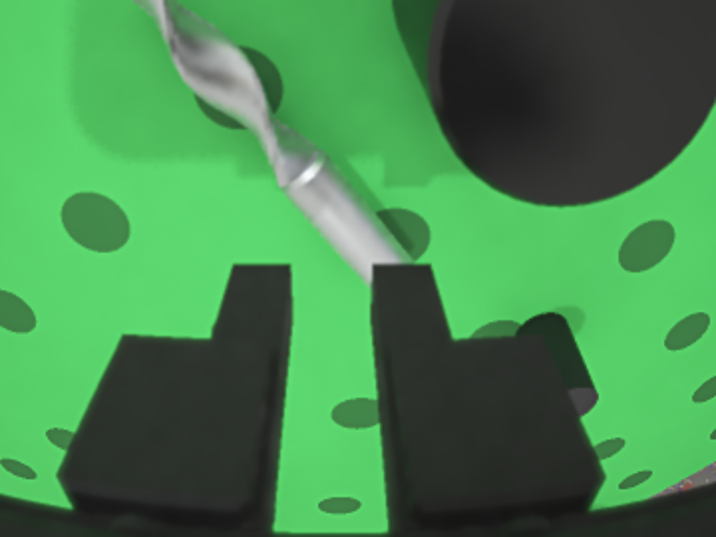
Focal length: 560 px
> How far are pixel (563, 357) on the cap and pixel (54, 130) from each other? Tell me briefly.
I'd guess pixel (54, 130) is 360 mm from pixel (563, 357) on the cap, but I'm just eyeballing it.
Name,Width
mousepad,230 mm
Roughly 143 mm in a straight line.
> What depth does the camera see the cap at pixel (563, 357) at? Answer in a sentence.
I'd estimate 147 mm.
